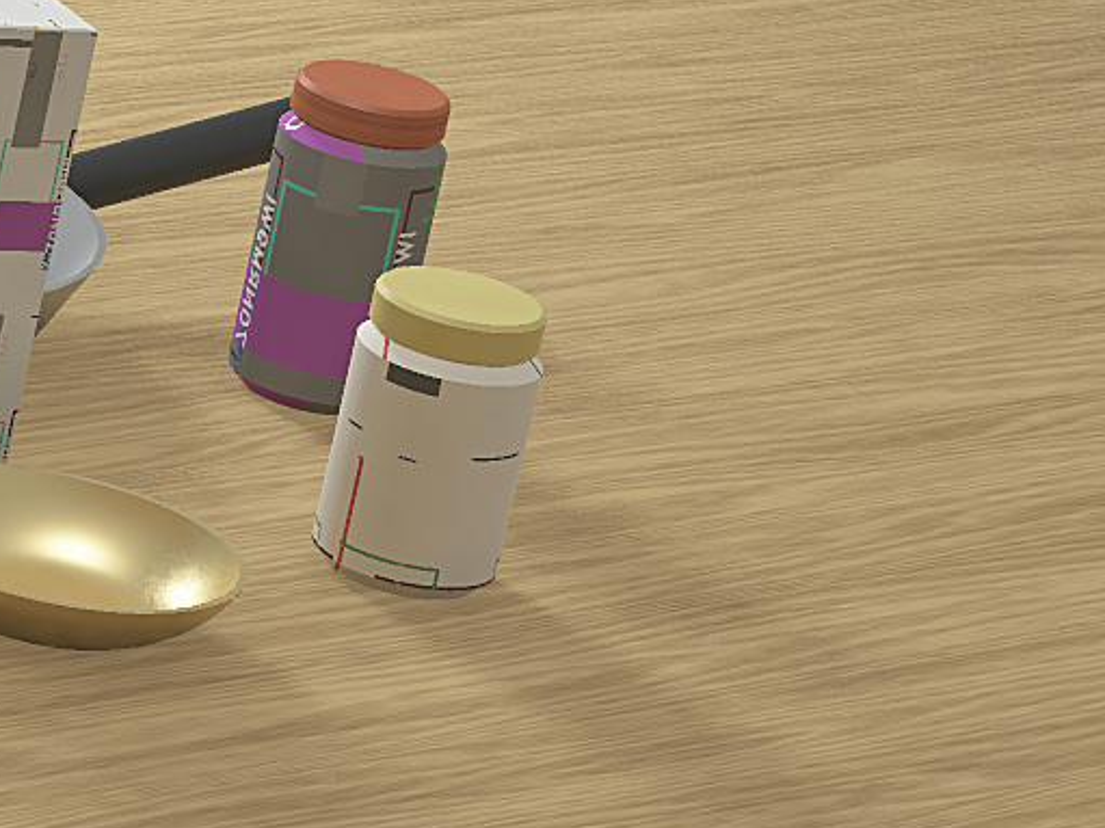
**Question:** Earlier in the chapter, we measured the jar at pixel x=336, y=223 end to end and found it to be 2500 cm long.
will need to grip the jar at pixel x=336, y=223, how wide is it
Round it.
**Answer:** roughly 6 cm

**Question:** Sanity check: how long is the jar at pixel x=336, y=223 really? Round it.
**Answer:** 2500 cm can't be right. It looks like about 12 cm.

